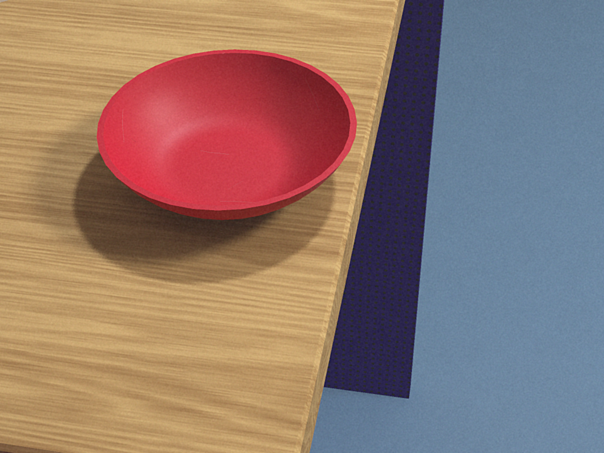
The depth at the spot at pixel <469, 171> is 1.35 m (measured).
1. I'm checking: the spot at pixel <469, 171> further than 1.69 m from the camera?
no
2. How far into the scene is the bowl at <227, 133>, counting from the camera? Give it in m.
0.4 m
